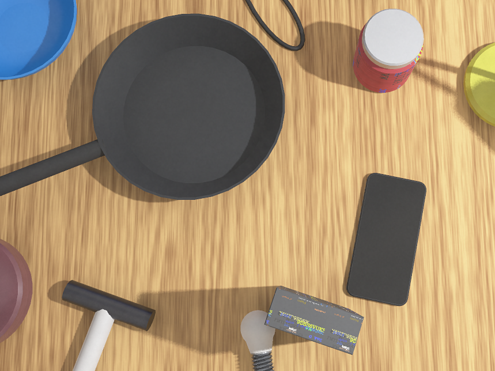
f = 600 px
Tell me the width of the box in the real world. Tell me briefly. That'd be about 3.9 cm.
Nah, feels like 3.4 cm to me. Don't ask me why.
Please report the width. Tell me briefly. My estimate is 3.9 cm.
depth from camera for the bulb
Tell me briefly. Close to 70.1 cm.
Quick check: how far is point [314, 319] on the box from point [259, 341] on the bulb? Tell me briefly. Close to 15.5 cm.
